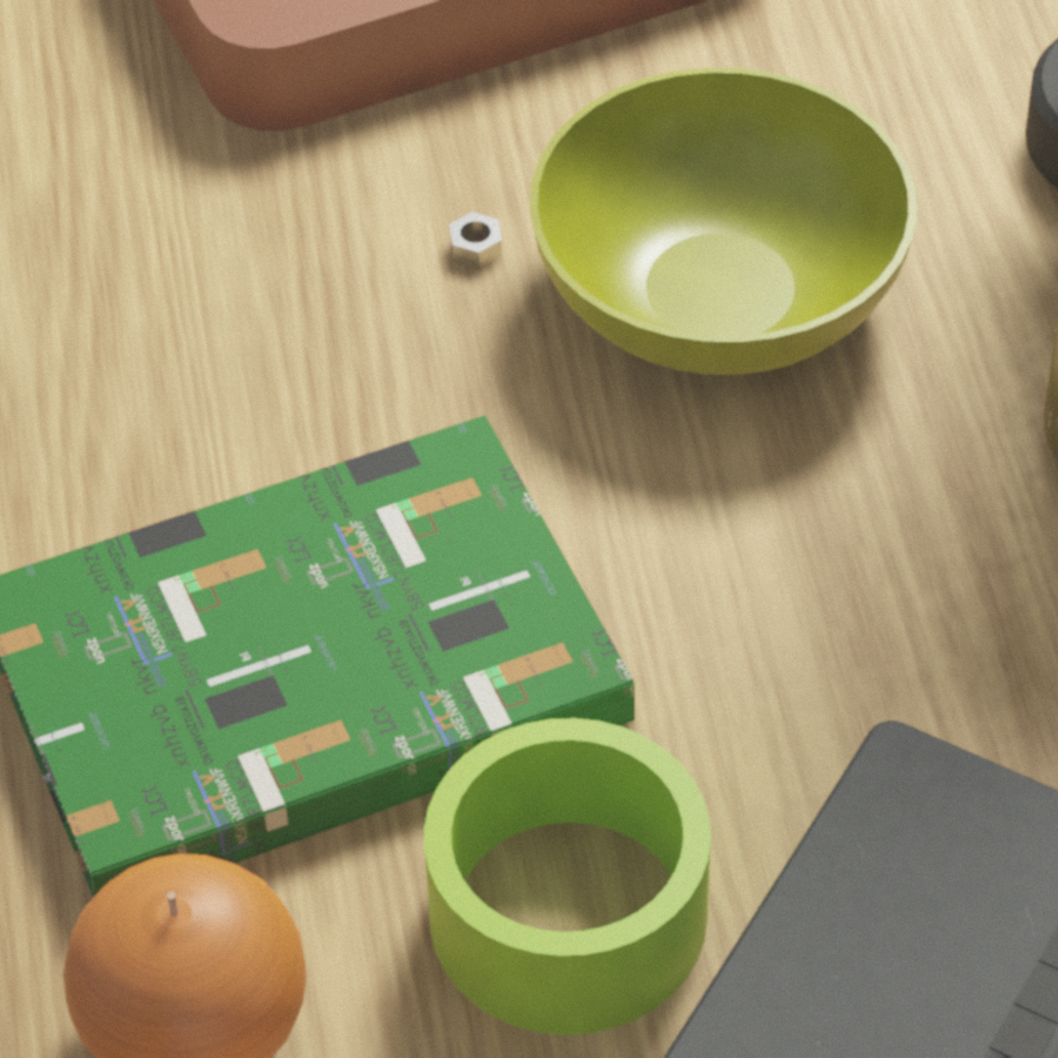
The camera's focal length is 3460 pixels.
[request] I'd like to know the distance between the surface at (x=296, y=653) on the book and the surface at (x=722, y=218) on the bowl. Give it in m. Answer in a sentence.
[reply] It comes to 0.28 m.
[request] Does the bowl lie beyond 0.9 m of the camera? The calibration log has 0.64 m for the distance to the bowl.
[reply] no
